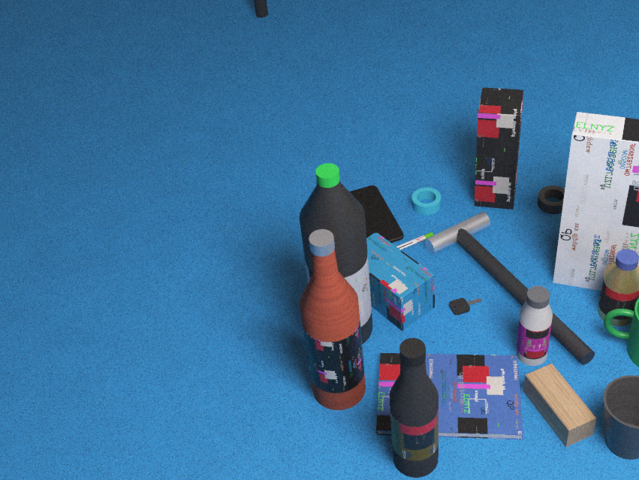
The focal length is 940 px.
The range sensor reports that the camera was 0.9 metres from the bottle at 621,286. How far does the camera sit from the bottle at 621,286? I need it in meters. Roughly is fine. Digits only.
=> 0.9
